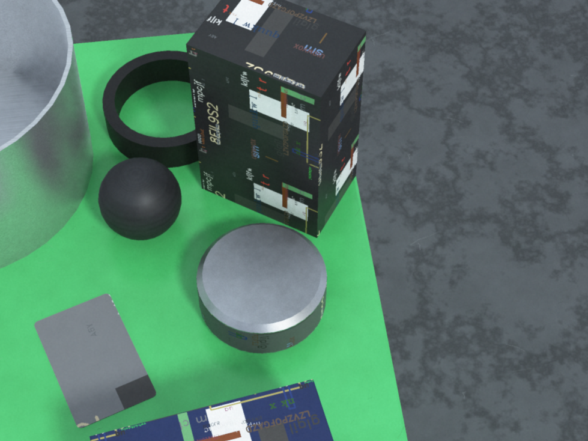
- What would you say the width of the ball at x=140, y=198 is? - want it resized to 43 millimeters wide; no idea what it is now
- 55 millimeters.
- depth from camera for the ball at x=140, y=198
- 768 millimeters.
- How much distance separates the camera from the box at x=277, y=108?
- 717 millimeters.
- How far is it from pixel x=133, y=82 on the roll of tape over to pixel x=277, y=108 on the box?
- 199 millimeters.
